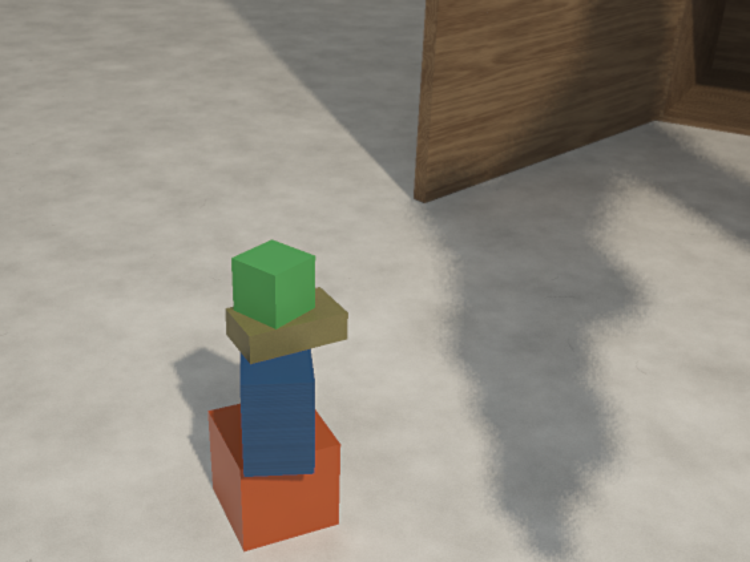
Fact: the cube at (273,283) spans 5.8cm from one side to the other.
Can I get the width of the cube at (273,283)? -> 5.8cm
